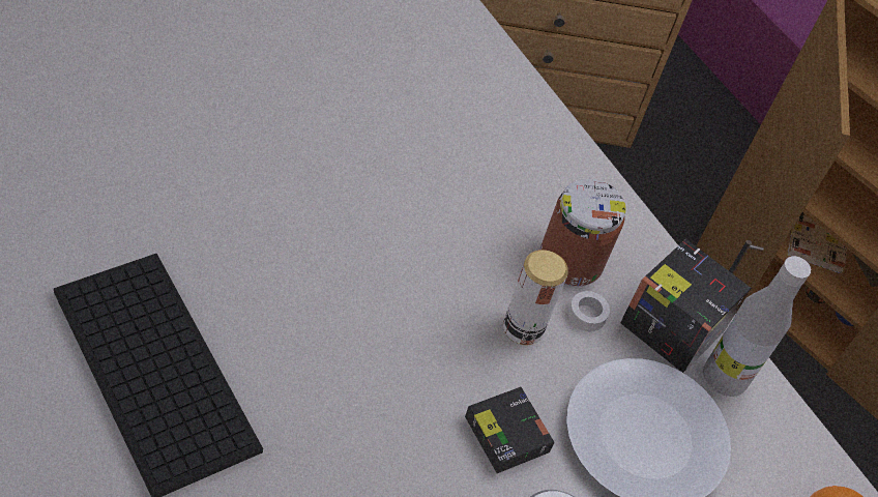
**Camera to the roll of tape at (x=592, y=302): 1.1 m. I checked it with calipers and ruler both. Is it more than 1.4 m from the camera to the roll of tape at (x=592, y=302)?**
no

